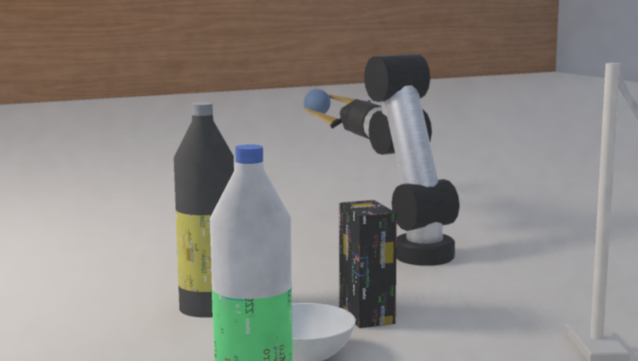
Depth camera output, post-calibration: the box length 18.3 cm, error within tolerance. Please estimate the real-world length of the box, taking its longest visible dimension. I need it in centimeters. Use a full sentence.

Along its longest axis, the box measures 18.3 cm.

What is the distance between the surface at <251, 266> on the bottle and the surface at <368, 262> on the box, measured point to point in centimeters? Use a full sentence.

The segment joining the surface at <251, 266> on the bottle and the surface at <368, 262> on the box has a length of 36.3 cm.

